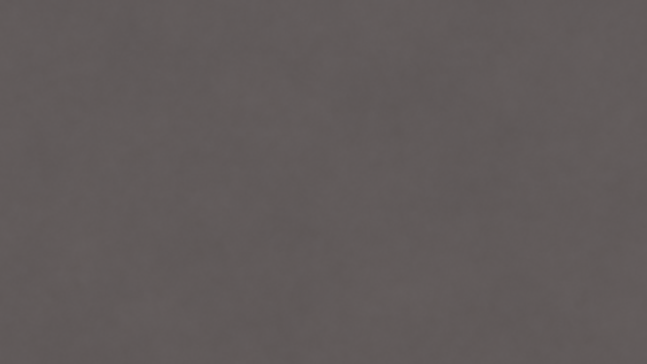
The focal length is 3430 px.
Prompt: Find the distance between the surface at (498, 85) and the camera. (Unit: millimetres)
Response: Approximately 1006 millimetres.

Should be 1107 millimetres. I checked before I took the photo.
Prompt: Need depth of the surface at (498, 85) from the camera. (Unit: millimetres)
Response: 1107 millimetres.

